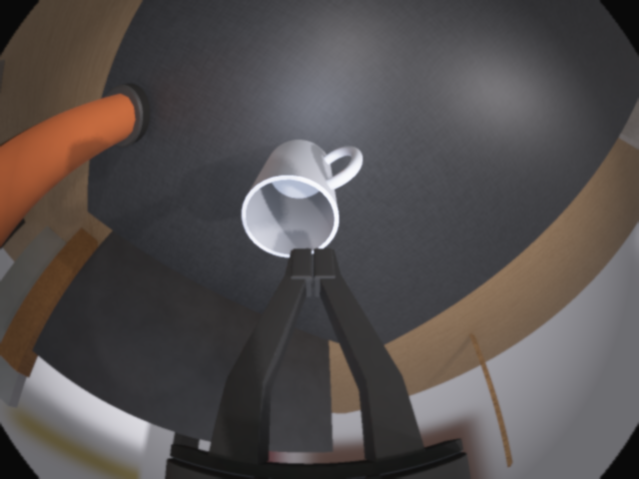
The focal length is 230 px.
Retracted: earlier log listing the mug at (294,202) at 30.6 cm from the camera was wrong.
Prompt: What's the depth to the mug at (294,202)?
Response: Approximately 28.6 cm.

